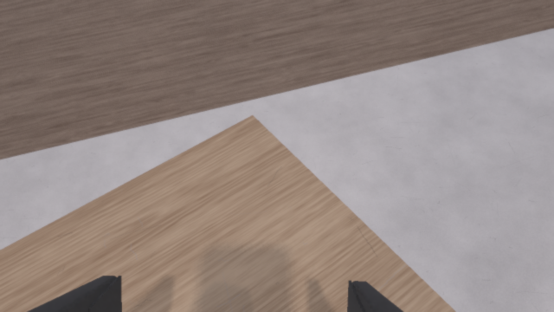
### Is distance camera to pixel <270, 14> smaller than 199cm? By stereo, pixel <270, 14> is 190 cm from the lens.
Yes.

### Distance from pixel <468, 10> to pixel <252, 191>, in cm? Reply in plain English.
183.7cm

